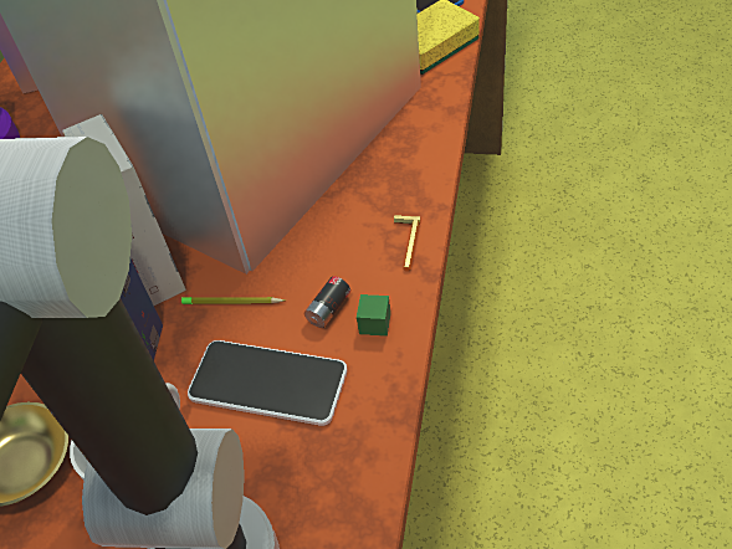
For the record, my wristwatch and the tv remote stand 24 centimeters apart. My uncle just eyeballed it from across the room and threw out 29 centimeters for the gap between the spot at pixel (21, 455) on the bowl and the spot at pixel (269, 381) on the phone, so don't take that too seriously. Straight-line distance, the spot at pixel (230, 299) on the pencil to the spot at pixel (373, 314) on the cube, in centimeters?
16.1 cm.
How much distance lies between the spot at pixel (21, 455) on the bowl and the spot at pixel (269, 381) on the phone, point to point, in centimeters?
24 cm.
